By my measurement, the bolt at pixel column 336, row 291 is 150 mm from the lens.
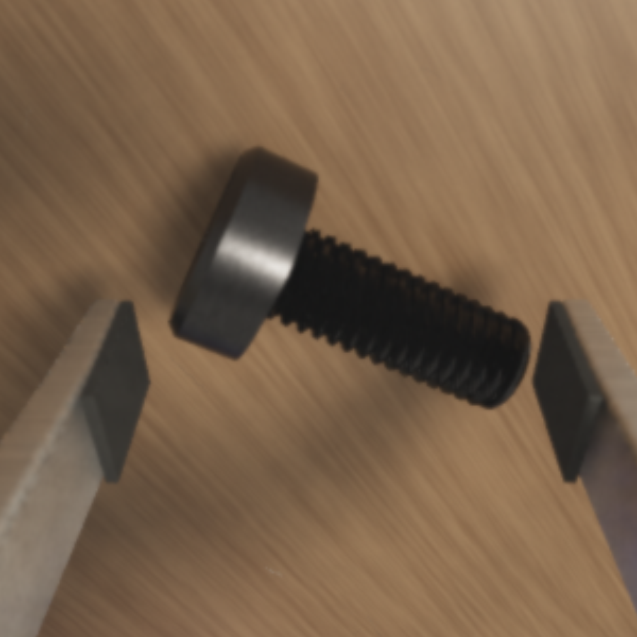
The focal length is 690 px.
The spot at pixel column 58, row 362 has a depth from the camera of 135 mm.
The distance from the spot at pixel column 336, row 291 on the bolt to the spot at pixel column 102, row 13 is 81 mm.
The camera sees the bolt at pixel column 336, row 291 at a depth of 150 mm.
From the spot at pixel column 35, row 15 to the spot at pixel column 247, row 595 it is 197 mm.
